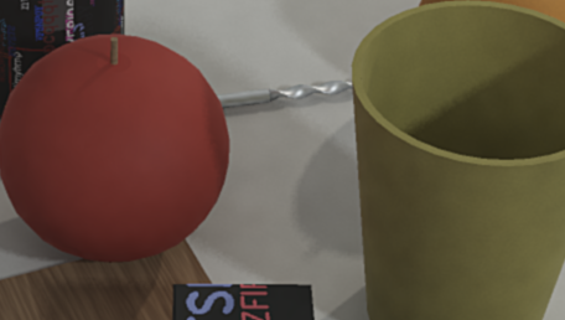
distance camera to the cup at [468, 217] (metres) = 0.659
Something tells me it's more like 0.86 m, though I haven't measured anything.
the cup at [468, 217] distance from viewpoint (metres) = 0.659
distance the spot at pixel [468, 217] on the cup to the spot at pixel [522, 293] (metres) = 0.048
